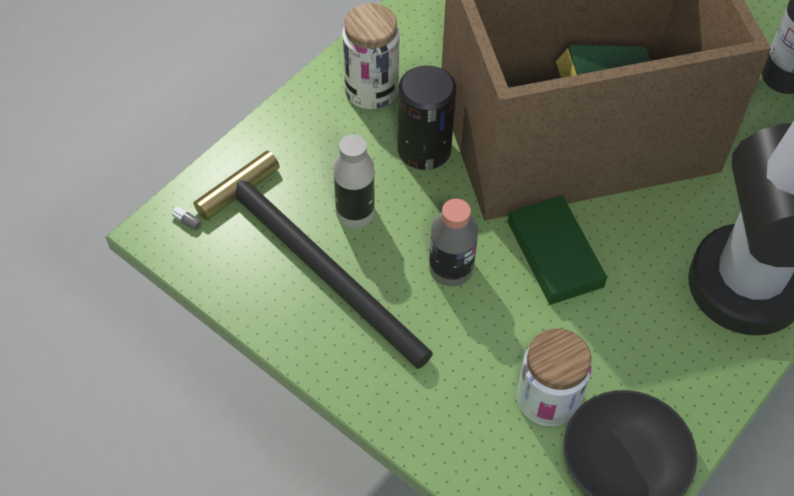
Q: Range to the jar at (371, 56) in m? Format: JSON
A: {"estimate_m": 1.4}
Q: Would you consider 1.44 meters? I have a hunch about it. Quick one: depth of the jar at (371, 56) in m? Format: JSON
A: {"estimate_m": 1.4}
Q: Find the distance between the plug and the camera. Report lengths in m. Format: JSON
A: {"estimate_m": 1.38}
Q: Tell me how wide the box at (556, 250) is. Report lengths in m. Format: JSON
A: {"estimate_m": 0.07}
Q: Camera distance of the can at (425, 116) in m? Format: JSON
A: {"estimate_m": 1.35}
